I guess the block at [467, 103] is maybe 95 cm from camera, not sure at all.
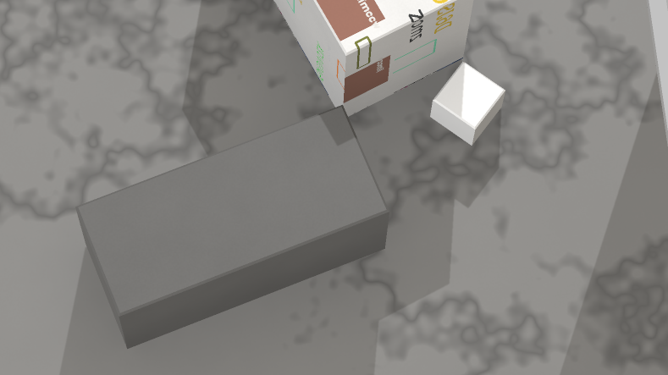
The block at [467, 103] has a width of 2.4 cm.
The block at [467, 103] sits 101.8 cm from the camera.
